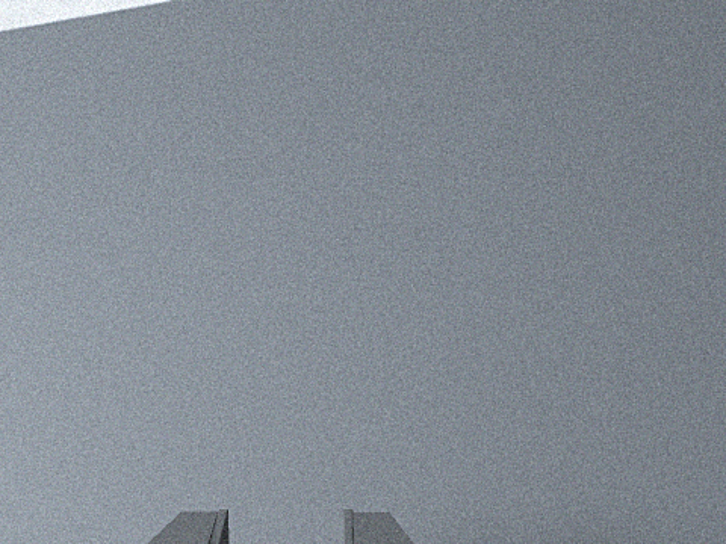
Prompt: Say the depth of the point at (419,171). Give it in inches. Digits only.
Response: 10.9

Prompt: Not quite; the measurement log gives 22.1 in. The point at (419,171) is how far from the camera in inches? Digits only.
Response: 22.1

